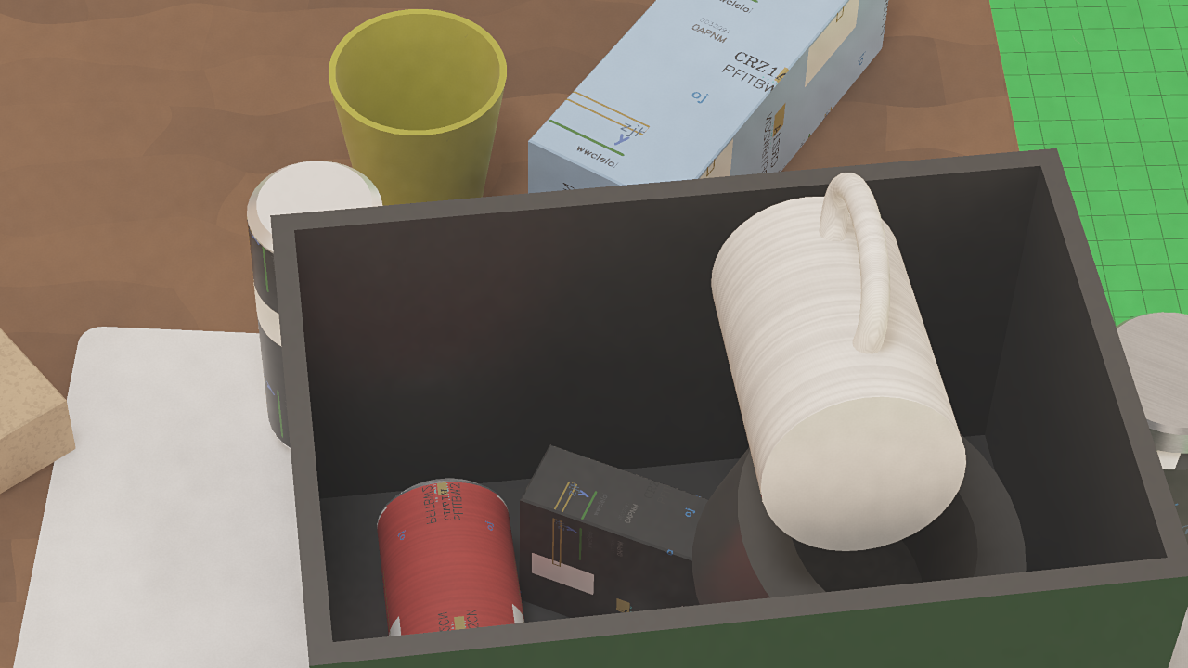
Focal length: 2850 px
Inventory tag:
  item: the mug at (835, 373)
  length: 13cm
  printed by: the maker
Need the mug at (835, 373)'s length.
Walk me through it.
True span ≈ 13.0 cm (given)
There's nothing to calculate: the length is 13.0 cm.
